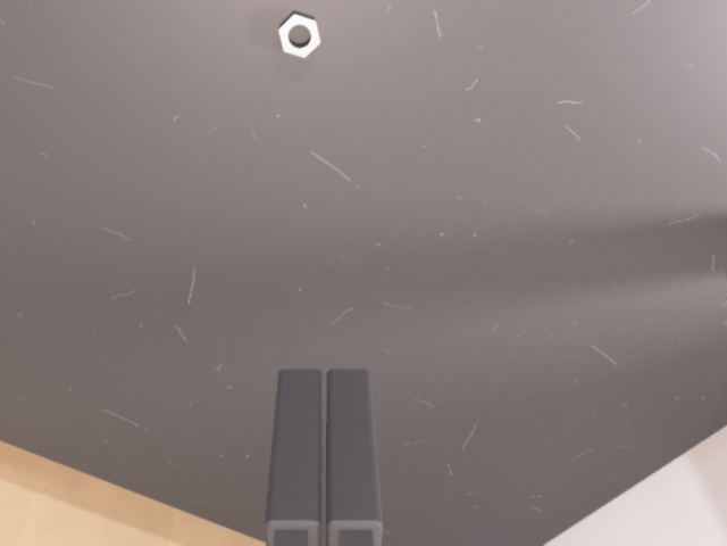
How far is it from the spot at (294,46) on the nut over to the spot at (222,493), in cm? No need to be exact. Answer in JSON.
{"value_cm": 39}
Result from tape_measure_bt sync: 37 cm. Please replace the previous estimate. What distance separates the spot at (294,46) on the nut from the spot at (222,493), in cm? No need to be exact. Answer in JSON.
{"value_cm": 37}
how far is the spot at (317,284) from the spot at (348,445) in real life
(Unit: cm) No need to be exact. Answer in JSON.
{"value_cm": 32}
